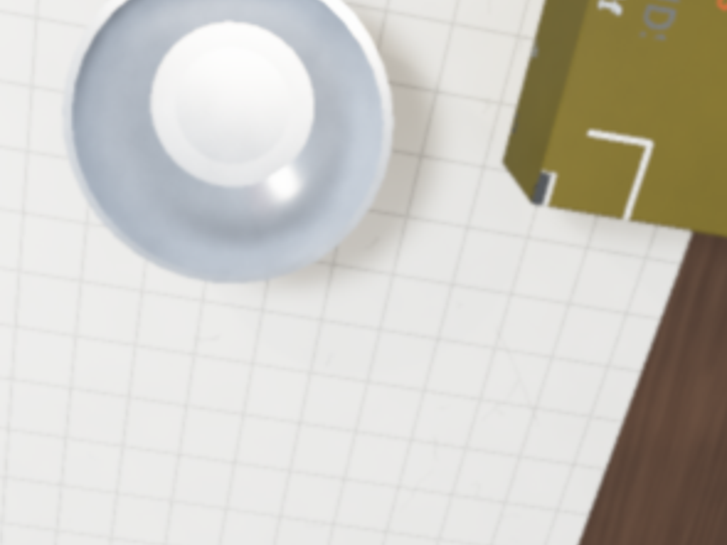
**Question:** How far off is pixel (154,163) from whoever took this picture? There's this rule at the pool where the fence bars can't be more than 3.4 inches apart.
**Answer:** 14.9 inches

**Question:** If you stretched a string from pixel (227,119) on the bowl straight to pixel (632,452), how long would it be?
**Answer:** 8.8 inches

